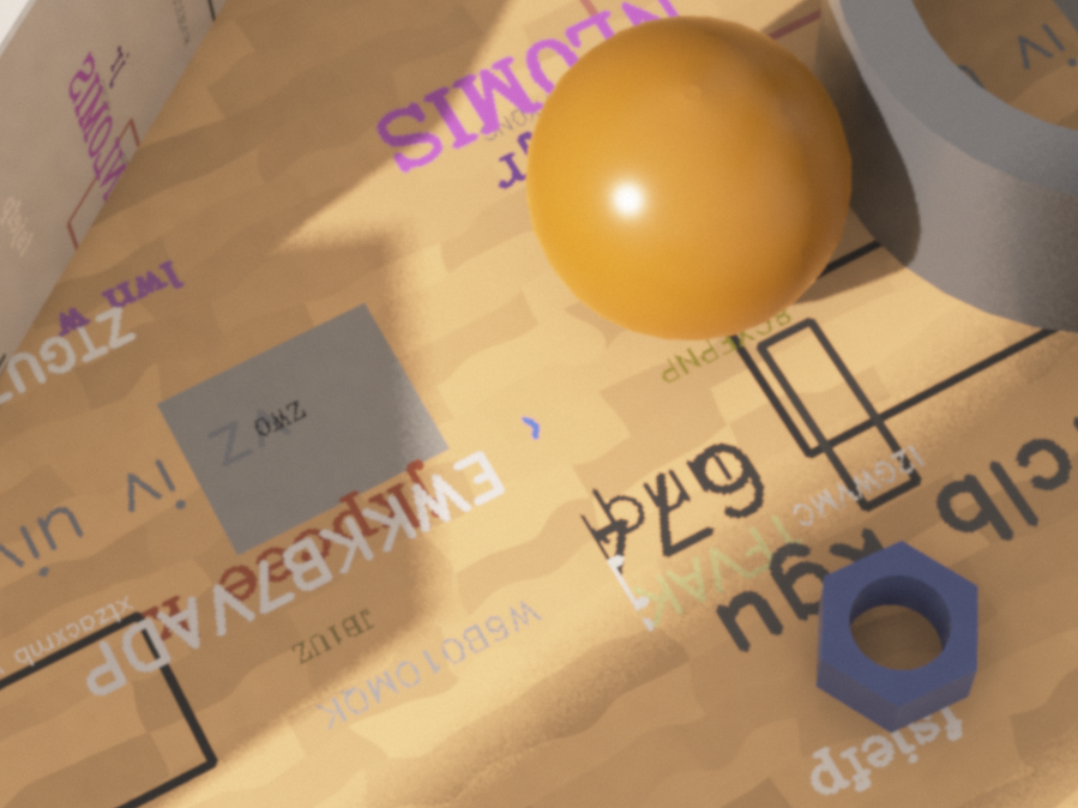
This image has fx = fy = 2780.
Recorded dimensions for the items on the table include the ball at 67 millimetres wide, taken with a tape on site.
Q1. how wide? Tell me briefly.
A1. 67 millimetres, as you mentioned.

